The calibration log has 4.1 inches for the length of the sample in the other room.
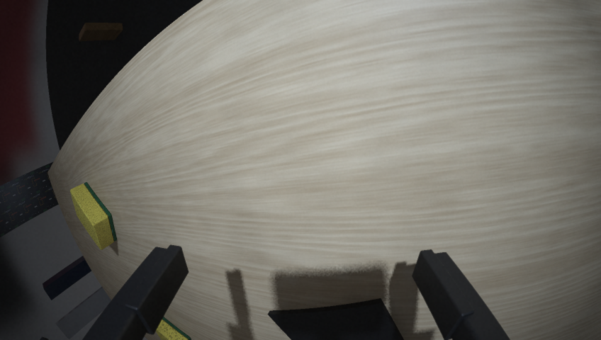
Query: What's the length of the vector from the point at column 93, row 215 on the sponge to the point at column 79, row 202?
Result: 1.6 inches.
